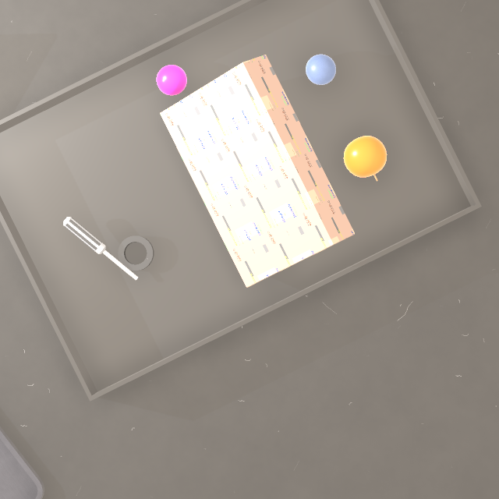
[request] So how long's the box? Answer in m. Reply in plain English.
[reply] It's 0.27 meters long.
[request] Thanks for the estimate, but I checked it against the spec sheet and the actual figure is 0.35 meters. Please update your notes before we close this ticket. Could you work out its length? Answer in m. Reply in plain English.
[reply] It's 0.35 meters long.
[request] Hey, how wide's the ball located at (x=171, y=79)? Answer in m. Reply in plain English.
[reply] 0.05 meters wide.
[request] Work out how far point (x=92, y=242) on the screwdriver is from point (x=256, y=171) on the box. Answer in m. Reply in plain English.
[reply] 0.34 meters
